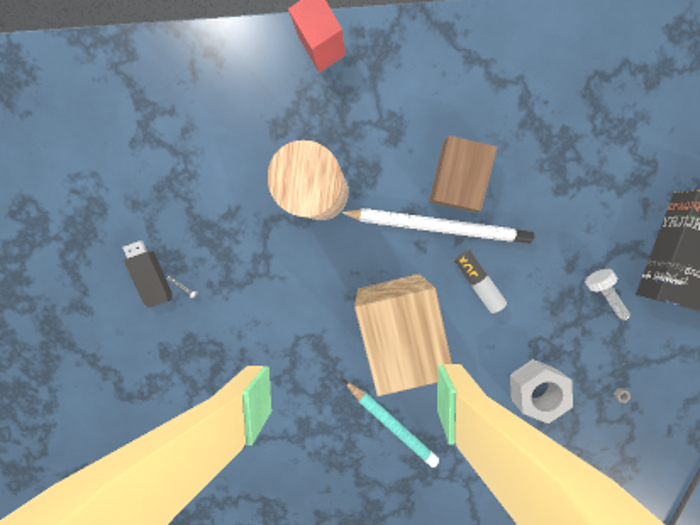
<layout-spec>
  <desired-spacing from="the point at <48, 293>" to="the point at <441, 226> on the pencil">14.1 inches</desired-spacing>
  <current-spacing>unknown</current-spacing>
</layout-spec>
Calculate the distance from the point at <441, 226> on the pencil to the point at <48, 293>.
It's about 11.9 inches.

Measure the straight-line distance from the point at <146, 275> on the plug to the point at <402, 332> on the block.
They're about 7.6 inches apart.

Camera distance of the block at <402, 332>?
That's 7.5 inches.

